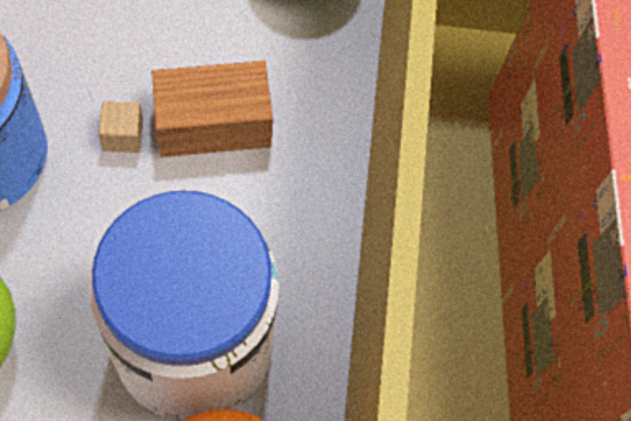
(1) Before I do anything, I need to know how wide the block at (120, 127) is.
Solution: about 2.5 centimeters
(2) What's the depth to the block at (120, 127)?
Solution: about 59.5 centimeters
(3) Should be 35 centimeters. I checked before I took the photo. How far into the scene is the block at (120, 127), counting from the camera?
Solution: 35 centimeters
